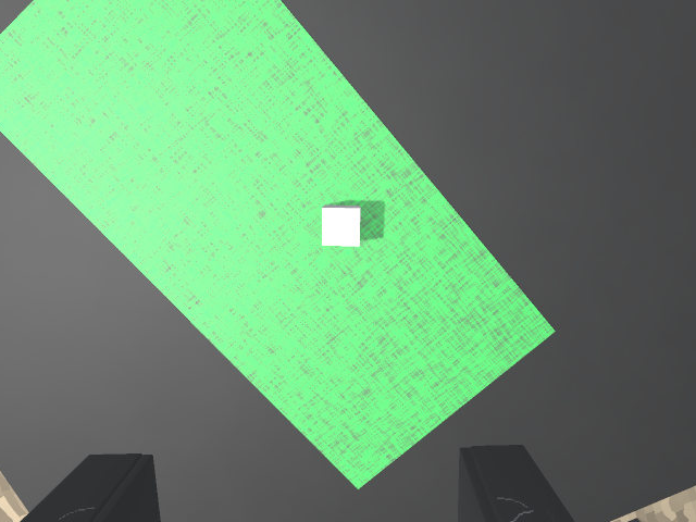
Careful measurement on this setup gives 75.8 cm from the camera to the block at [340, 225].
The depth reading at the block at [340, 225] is 75.8 cm.
